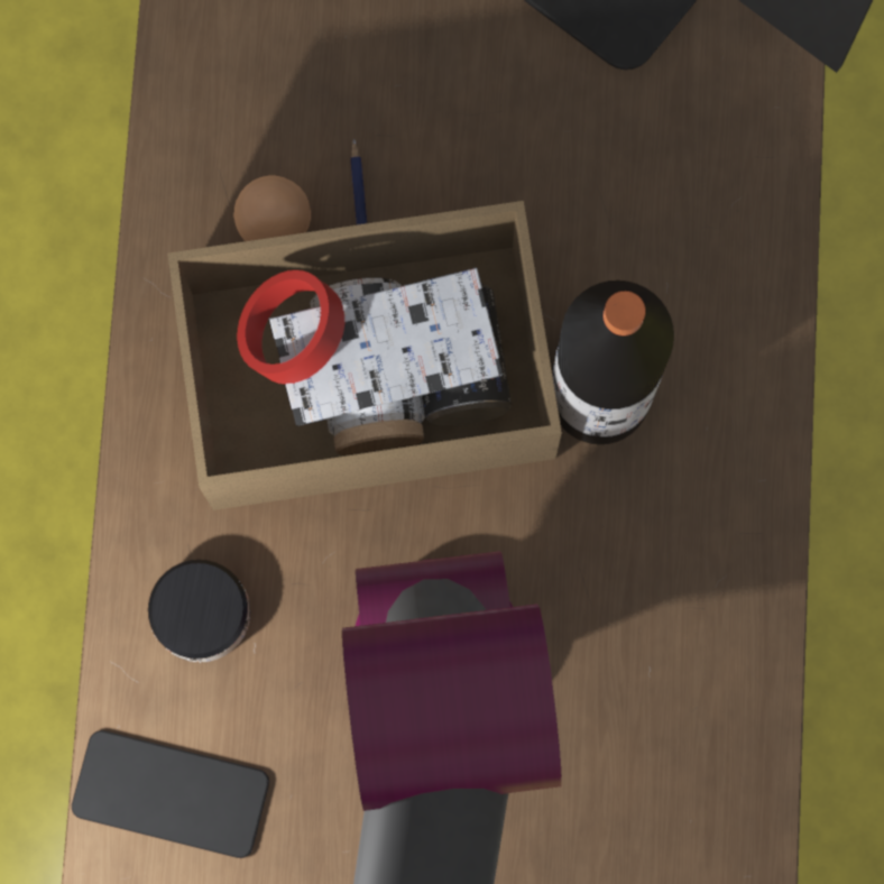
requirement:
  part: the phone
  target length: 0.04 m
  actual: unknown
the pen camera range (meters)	2.12
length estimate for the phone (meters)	0.16
